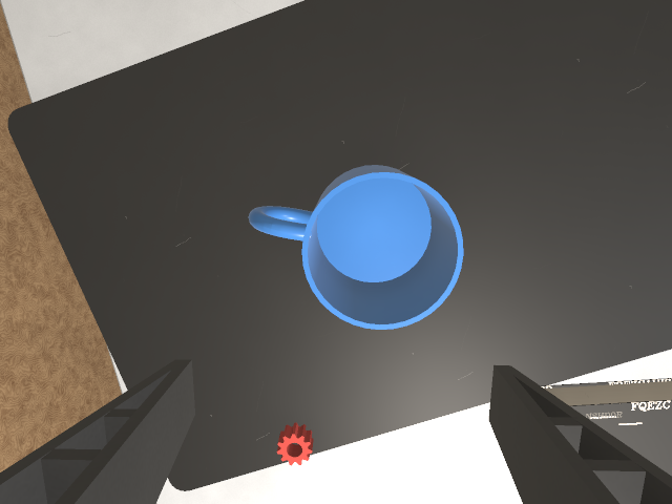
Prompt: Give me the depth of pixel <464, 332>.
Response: Approximately 37.5cm.

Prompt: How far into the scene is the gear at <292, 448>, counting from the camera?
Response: Approximately 39.1cm.

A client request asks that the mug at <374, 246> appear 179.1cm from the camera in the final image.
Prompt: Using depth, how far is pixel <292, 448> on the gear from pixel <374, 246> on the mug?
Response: Approximately 17cm.

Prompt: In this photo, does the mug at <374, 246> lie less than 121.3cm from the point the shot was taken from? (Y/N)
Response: Y.

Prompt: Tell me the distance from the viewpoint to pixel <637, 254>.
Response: Approximately 36cm.

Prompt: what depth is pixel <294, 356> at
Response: Approximately 38.2cm.

